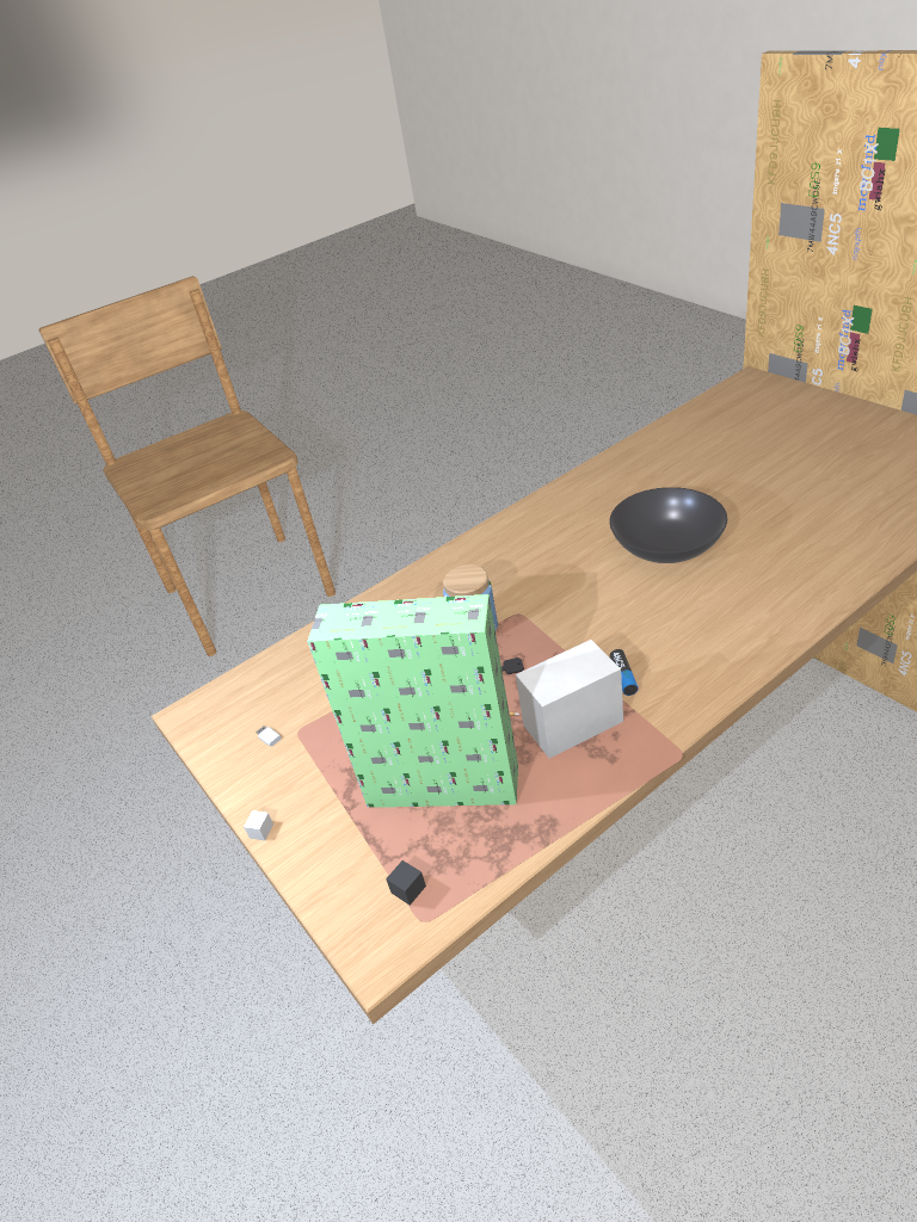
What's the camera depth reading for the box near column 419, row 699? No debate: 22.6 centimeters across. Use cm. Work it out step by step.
Physical size ≈ 22.6 cm, as given
Opposite edges: (332, 709), (506, 698)
Apparent size = √((506 - 332)² + (709 - 698)²) = 174 px
Focal length ≈ 860 px
Depth = focal length × physical size / apparent size = 860 × 22.6 / 174 = 111.7 cm
